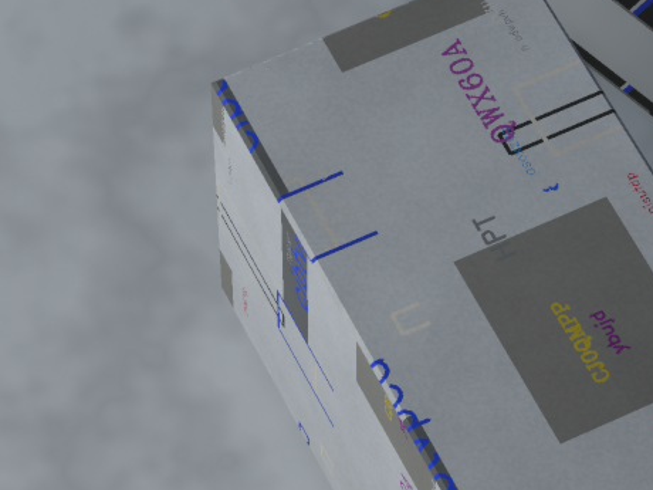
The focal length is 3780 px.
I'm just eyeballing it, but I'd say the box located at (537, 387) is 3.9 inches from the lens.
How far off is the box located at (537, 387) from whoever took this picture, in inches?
I'd estimate 25.3 inches.
